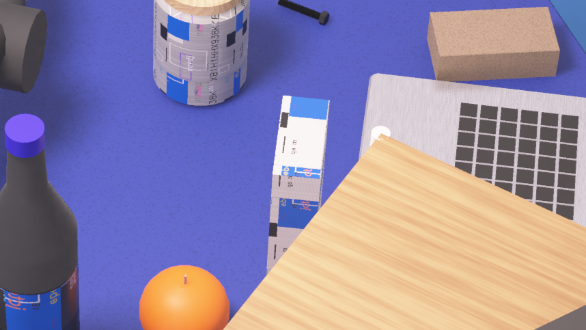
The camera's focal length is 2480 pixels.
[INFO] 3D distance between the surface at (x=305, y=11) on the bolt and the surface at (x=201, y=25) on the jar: 0.2 m
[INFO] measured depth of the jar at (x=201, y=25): 2.2 m
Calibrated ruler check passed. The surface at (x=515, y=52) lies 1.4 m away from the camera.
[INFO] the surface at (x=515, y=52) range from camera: 1.4 m
